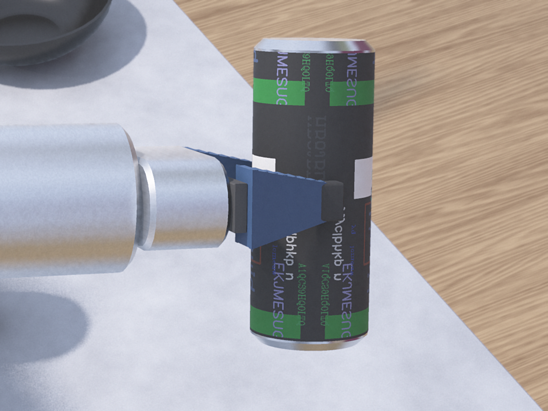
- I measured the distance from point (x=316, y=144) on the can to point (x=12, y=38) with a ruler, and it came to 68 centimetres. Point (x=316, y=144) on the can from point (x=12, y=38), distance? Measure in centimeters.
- 68 centimetres
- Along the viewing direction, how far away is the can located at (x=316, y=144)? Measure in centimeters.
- approximately 64 centimetres
